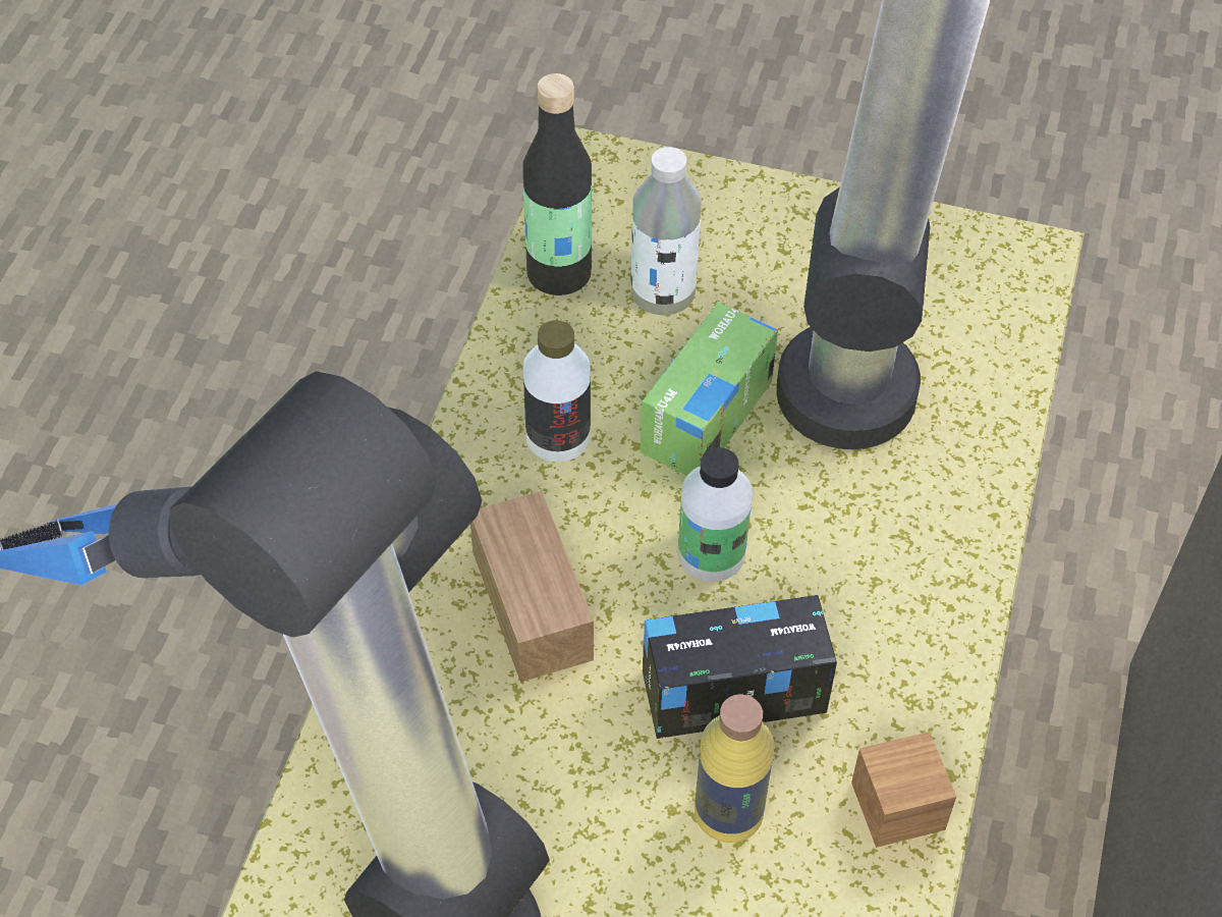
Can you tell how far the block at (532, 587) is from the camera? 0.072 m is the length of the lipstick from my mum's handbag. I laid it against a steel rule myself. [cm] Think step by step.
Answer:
True size ≈ 14.4 cm
Endpoints: (502, 502), (563, 668)
Size in the image = √((563 − 502)² + (668 − 502)²) = 177 px
Focal length ≈ 1970 px
Distance from the camera = focal length × true size / size in the image = 1970 × 14.4 / 177 = 160.3 cm
